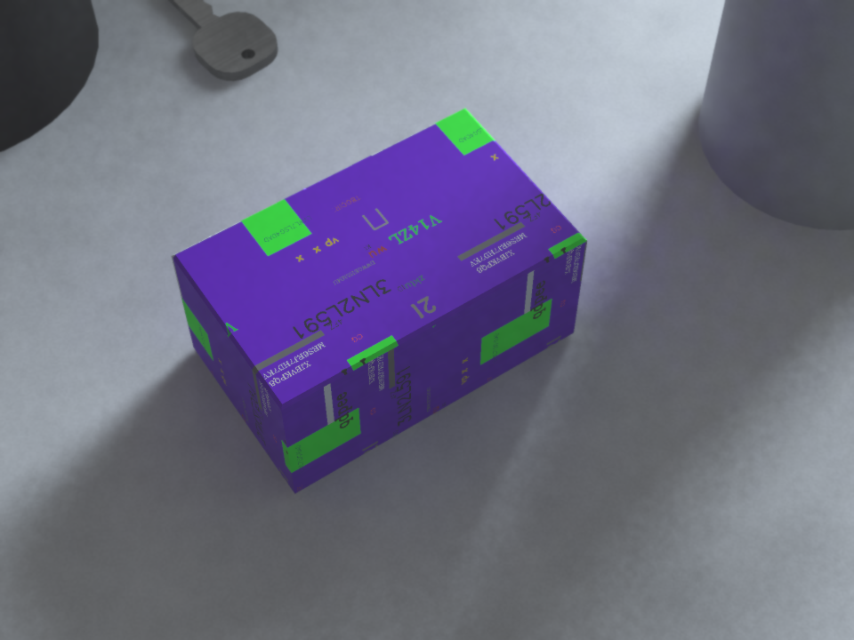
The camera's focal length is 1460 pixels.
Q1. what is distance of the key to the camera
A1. 417 millimetres

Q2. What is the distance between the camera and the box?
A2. 323 millimetres

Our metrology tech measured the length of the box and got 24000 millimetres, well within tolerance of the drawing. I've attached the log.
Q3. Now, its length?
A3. Roughly 89 millimetres. The 24000 millimetres figure must have the wrong number or unit.

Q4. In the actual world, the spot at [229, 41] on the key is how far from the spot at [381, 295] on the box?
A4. 128 millimetres

